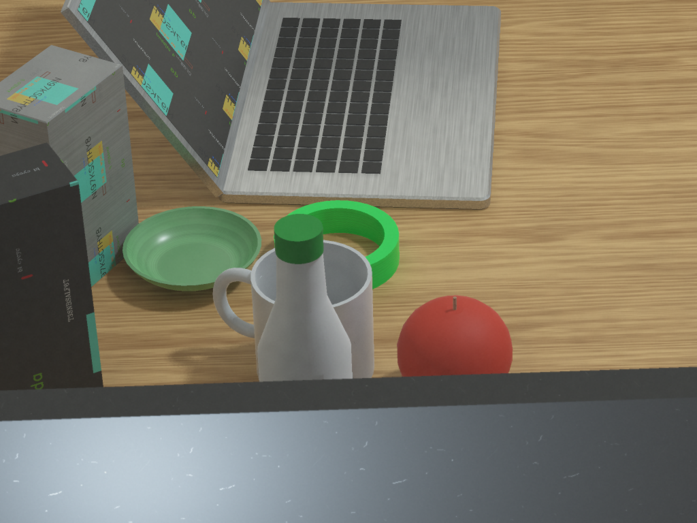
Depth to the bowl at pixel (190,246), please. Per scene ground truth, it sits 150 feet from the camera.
That 150 feet doesn't fit this picture. I'd estimate 5.5 feet.
